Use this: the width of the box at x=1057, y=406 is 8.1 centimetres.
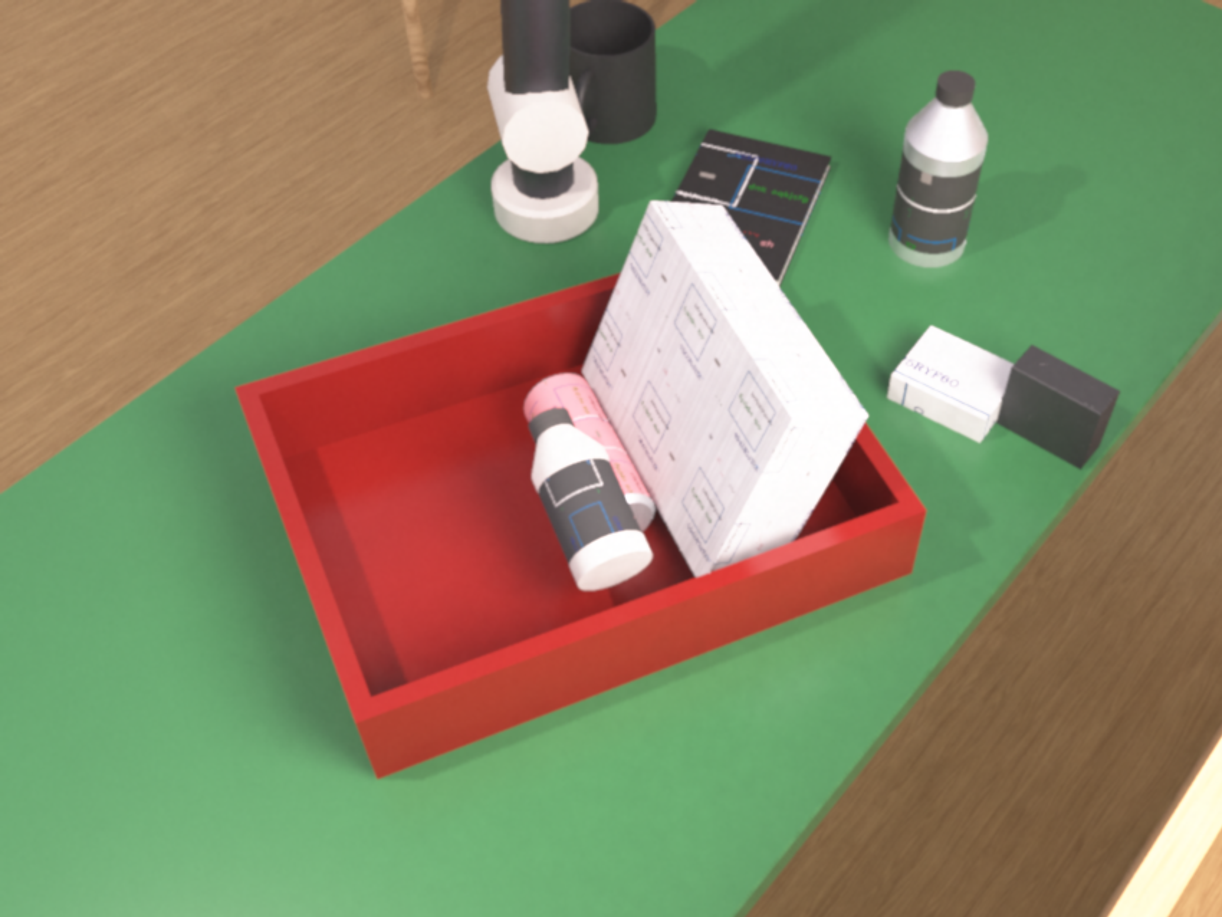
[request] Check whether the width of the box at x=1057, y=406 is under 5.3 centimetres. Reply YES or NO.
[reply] NO.
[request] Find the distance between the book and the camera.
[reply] Around 123.9 centimetres.
